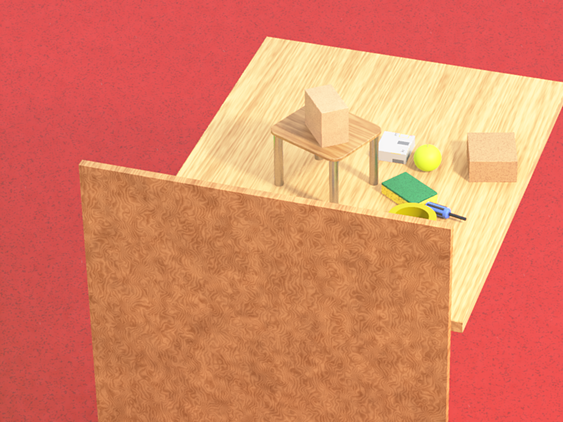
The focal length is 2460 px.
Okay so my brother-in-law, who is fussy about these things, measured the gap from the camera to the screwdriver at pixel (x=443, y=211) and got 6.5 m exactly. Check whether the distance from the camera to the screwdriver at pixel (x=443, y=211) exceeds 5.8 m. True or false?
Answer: true
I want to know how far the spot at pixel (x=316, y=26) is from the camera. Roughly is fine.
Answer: 9.4 m
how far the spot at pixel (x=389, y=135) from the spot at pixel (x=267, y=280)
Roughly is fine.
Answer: 0.9 m
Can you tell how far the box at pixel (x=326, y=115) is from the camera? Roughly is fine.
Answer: 6.4 m
